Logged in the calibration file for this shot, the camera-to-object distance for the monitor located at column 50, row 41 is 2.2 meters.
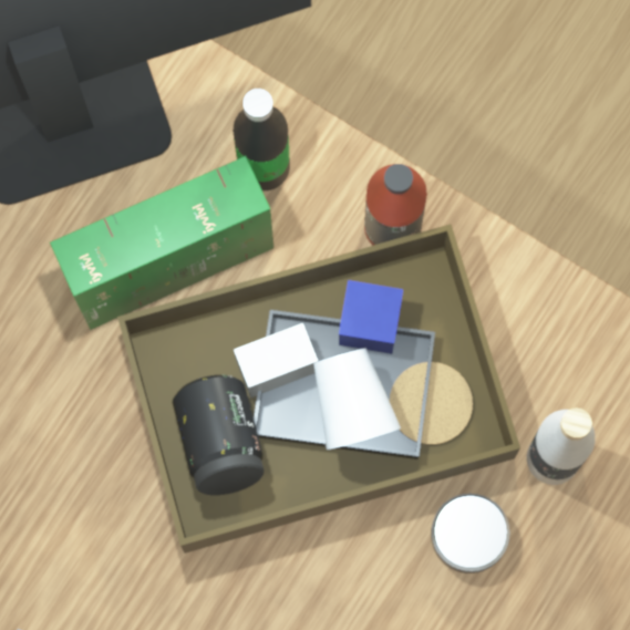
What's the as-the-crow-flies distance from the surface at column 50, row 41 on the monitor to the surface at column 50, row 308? 0.35 meters
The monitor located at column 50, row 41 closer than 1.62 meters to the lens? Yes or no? No
